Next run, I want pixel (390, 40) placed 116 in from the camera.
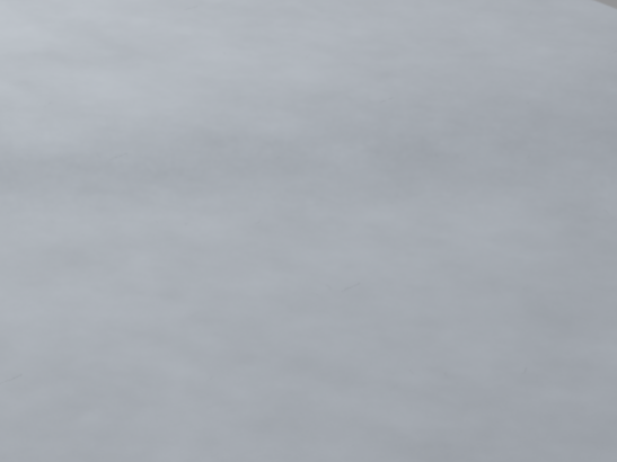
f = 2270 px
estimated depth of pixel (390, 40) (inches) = 61
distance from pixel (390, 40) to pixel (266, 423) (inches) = 23
